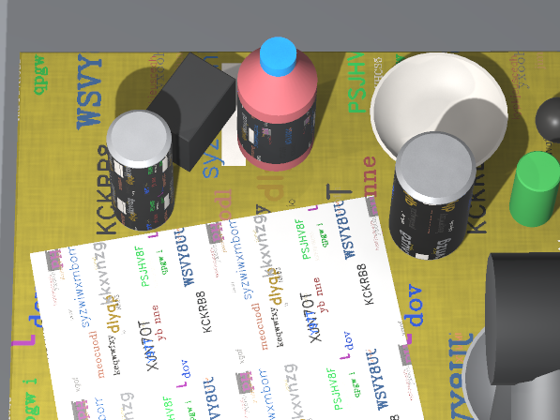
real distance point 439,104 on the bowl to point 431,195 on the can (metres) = 0.18
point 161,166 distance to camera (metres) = 2.45
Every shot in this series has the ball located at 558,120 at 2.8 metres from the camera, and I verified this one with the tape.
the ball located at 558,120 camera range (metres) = 2.8
